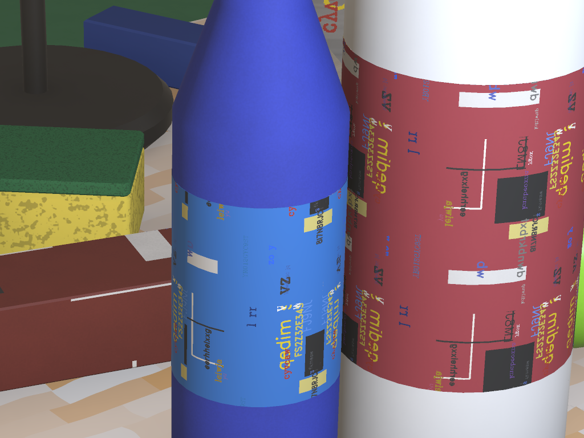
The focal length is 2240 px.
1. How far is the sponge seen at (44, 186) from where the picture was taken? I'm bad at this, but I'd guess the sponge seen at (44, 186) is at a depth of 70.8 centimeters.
93.7 centimeters
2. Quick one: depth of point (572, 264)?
78.5 centimeters
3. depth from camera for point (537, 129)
74.4 centimeters
